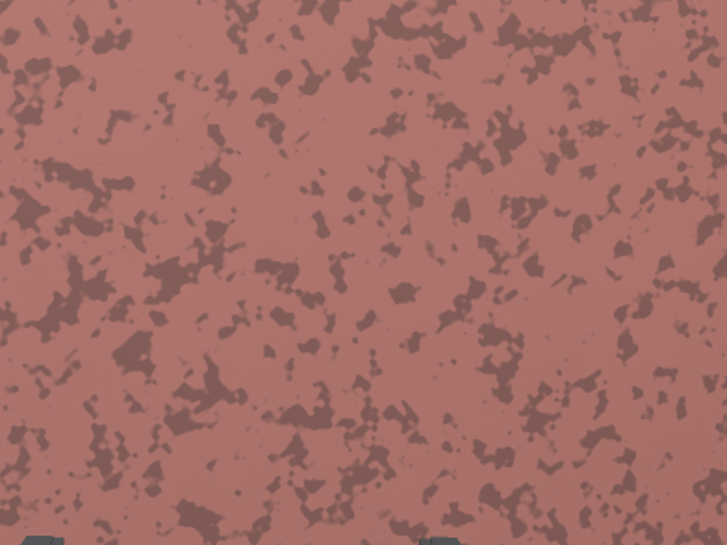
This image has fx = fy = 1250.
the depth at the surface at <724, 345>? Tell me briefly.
The surface at <724, 345> has a depth from the camera of 9.7 in.
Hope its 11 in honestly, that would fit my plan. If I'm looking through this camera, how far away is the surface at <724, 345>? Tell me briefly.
The surface at <724, 345> is at a depth of 9.7 in.
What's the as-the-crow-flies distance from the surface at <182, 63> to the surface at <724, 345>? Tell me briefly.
The straight-line distance between the surface at <182, 63> and the surface at <724, 345> is 4.5 in.
